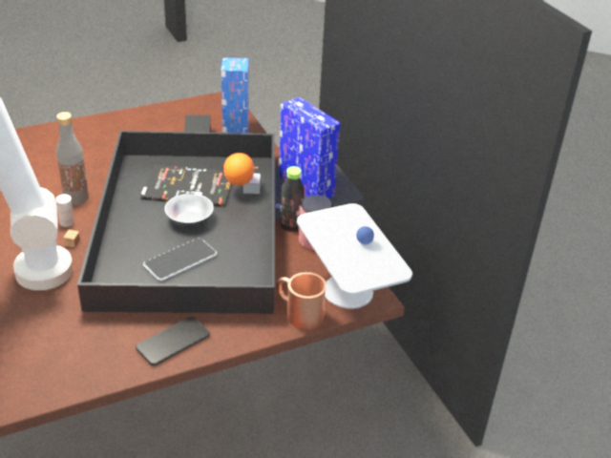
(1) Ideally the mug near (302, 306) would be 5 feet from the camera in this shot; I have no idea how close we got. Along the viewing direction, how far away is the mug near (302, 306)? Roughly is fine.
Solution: approx. 6 feet
